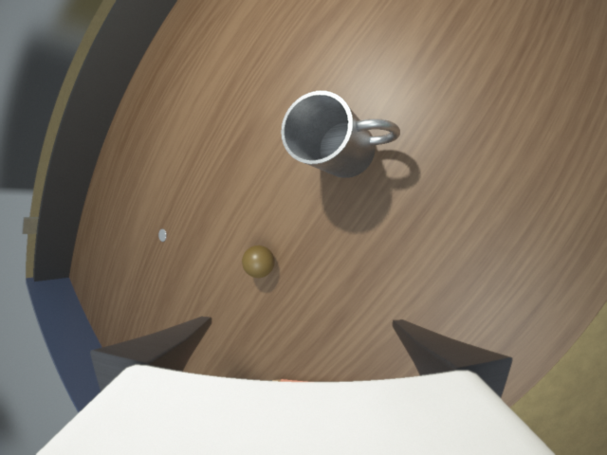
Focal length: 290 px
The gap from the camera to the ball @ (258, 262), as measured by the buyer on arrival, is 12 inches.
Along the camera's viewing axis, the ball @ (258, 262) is 12 inches out.
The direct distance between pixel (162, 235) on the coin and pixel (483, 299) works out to 17.2 inches.
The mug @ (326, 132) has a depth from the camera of 11.8 inches.
